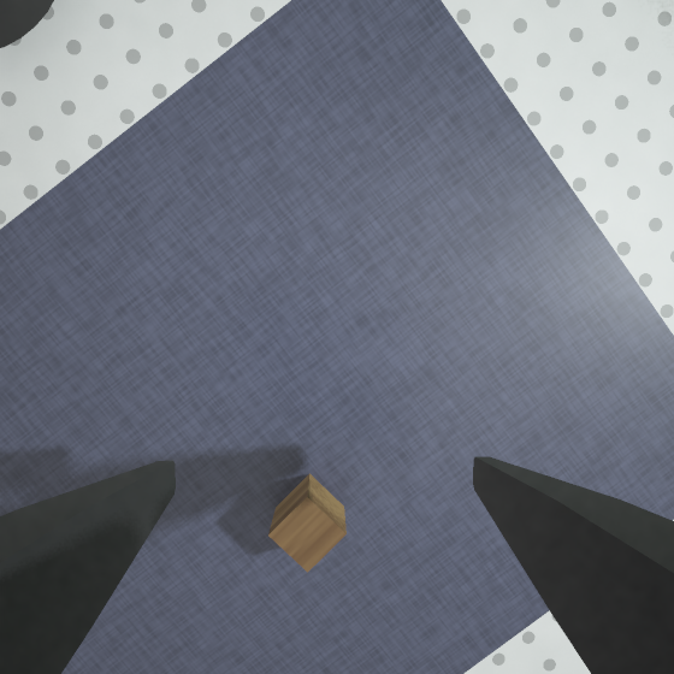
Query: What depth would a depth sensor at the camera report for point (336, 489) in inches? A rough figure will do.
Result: about 7 in
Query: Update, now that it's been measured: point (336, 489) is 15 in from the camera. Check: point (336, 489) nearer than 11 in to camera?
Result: no
